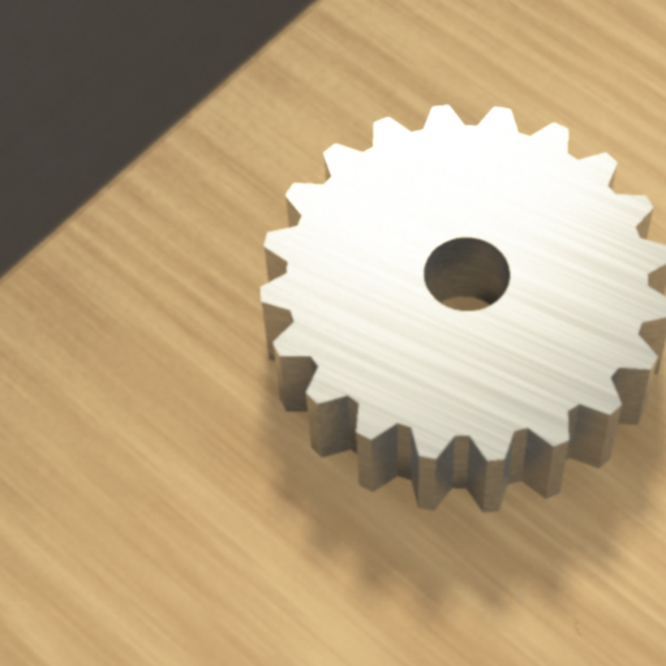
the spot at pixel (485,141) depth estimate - 26.6 cm.
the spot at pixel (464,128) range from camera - 26.7 cm.
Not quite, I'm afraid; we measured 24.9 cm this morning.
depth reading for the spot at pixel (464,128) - 24.9 cm.
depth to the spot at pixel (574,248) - 24 cm.
